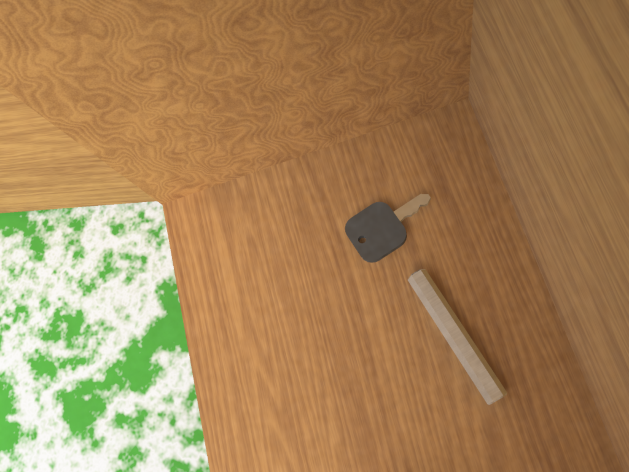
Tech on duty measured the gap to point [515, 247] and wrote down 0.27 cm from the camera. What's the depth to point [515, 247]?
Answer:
It looks closer to 0.267 m, so I'd double-check that 0.27 cm.
